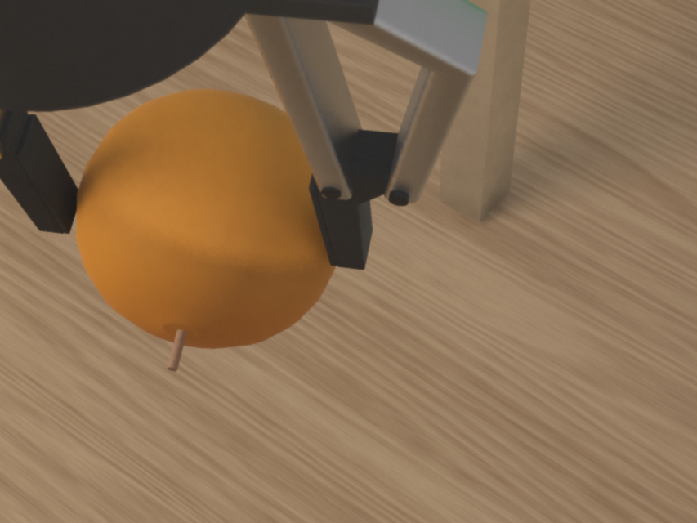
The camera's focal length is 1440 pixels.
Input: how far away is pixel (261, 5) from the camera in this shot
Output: 25.4 centimetres
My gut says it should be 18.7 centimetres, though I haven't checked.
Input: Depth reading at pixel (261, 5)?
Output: 25.4 centimetres
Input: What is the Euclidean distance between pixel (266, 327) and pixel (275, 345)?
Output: 122.7 centimetres
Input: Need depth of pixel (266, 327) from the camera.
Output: 35.8 centimetres
